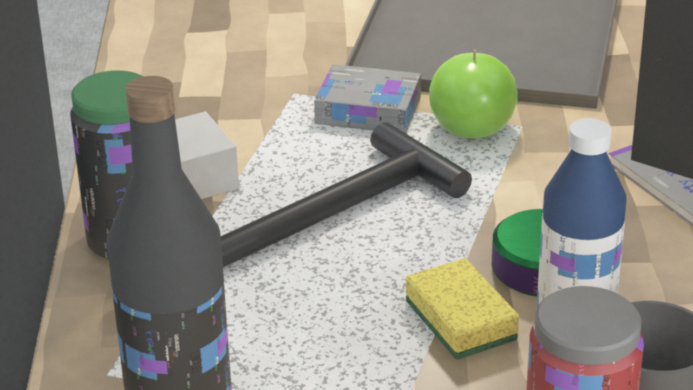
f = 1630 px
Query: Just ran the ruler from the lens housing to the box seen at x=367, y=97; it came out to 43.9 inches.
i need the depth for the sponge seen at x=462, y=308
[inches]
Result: 36.2
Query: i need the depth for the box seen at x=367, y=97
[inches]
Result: 43.9
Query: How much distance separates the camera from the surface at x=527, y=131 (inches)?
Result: 43.8
